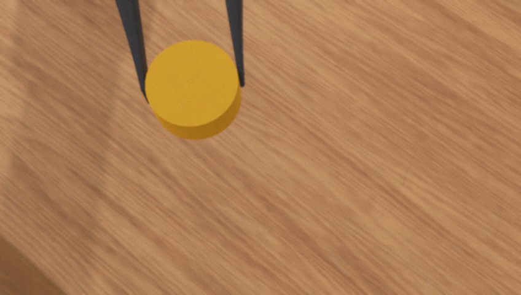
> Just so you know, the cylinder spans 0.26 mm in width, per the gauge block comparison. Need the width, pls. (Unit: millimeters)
Roughly 45 mm. The 0.26 mm figure must have the wrong number or unit.
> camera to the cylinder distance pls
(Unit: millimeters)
366 mm
